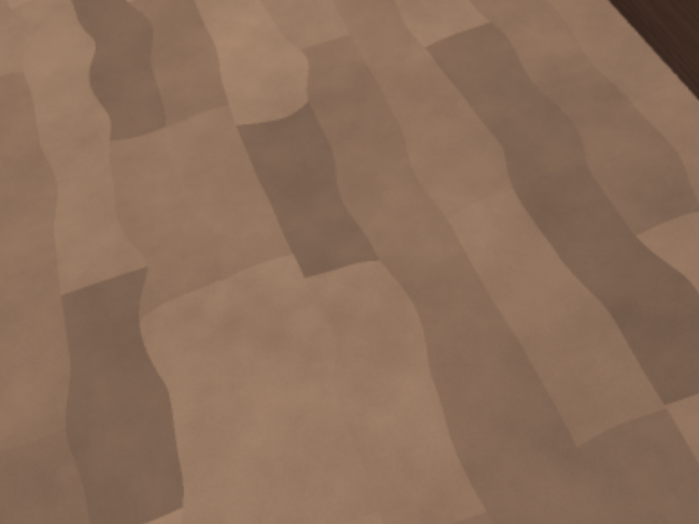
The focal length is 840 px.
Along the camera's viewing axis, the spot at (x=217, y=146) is 44.3 cm out.
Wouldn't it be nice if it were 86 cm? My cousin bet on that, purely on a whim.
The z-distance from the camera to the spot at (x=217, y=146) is 44.3 cm.
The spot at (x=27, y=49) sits 51.7 cm from the camera.
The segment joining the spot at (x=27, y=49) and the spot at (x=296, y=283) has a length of 25.8 cm.
